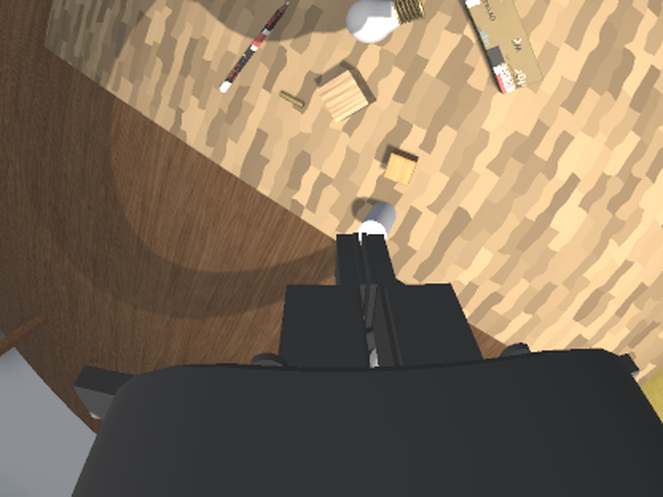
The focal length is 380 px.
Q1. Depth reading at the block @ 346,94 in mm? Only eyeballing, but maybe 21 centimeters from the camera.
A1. about 347mm

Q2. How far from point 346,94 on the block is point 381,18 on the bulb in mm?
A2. about 83mm

